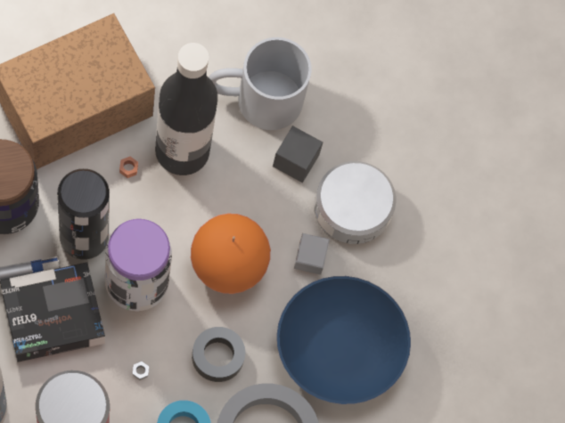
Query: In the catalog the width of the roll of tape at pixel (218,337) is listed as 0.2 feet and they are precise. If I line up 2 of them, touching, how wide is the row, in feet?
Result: That comes to 0.4 feet.
